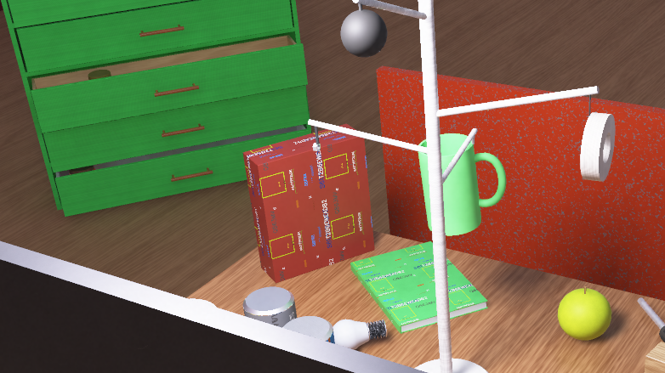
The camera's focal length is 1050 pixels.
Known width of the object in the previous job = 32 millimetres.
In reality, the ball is 41 millimetres wide.
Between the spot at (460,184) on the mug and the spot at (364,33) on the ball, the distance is 386 millimetres.
